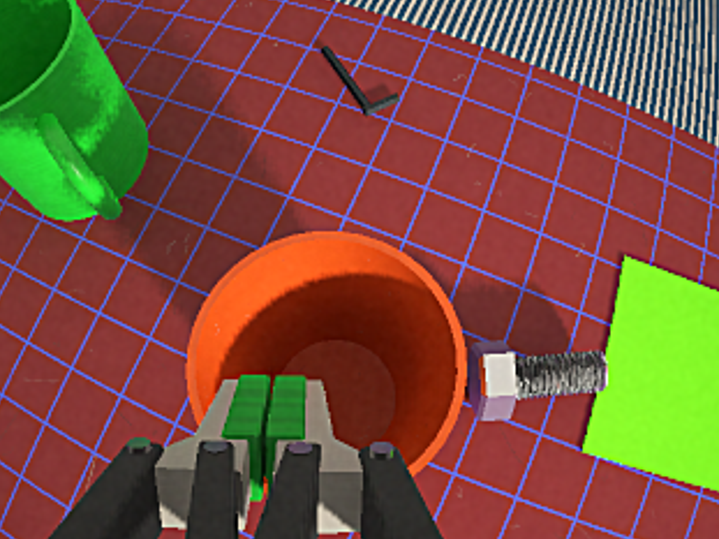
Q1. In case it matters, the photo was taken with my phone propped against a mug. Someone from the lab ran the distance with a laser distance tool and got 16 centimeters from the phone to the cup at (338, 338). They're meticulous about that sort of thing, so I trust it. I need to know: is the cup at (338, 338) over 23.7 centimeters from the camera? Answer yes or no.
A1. no

